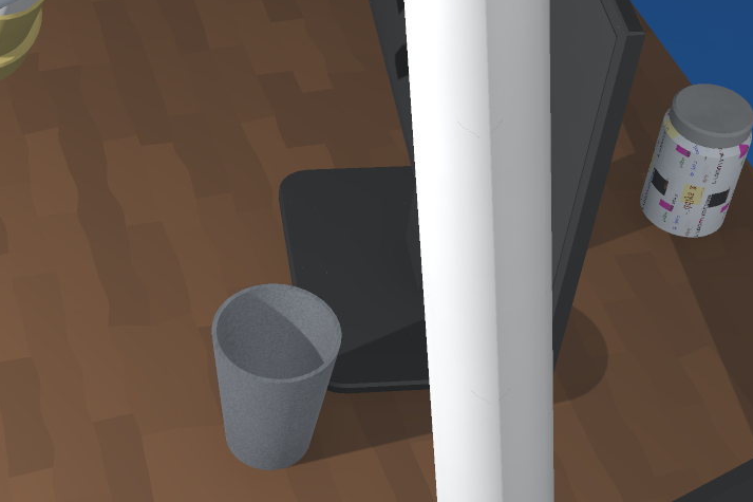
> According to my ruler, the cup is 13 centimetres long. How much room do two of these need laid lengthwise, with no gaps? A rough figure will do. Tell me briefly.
That comes to 26 centimetres.
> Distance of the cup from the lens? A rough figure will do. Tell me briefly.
The depth of the cup is 111 centimetres.
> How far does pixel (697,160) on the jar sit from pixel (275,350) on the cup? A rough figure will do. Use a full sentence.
The straight-line distance between pixel (275,350) on the cup and pixel (697,160) on the jar is 38 centimetres.
